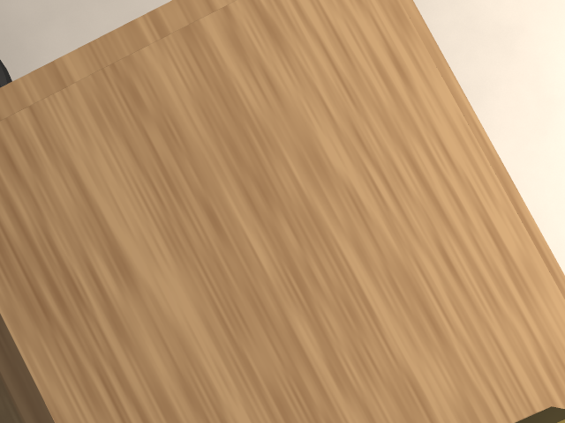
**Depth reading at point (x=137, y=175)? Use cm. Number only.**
42.2

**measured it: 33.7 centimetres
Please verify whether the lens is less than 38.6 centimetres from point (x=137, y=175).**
yes

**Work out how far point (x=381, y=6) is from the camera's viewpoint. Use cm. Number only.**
34.2

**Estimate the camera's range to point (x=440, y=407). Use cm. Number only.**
33

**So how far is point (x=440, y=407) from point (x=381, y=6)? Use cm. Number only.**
11

